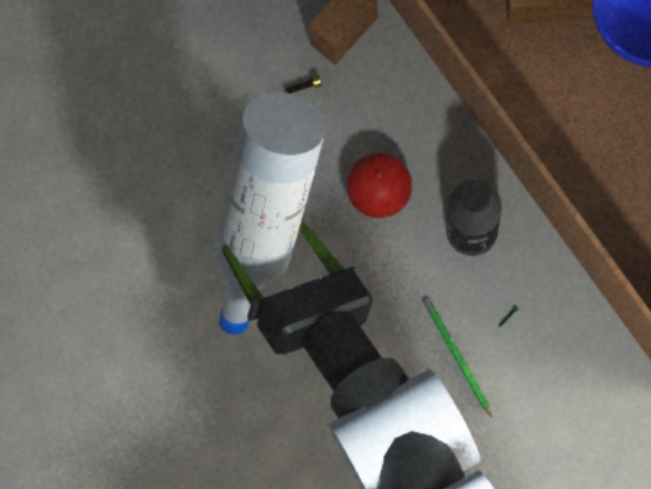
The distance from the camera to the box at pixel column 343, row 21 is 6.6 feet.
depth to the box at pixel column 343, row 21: 6.6 feet
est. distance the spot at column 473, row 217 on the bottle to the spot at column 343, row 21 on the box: 0.7 feet
